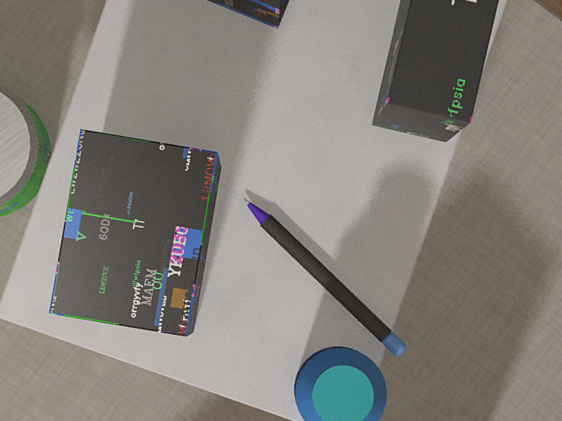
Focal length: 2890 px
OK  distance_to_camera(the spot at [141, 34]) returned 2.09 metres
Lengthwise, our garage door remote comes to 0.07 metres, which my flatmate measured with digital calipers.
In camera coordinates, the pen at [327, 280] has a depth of 2.07 metres.
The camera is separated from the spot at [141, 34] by 2.09 metres.
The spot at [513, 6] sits 2.32 metres from the camera.
